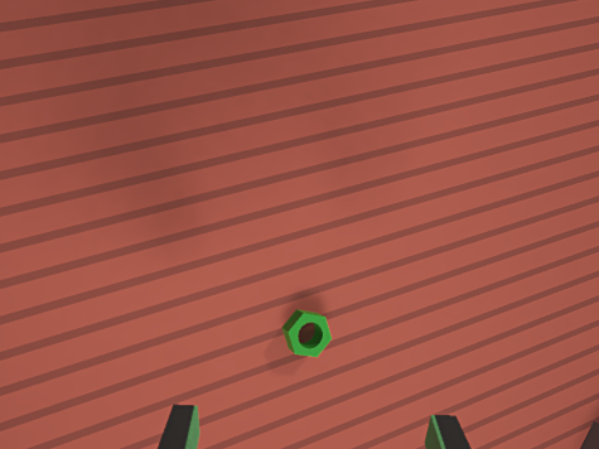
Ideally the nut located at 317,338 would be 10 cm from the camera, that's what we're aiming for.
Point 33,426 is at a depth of 17 cm.
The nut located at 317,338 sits 20 cm from the camera.
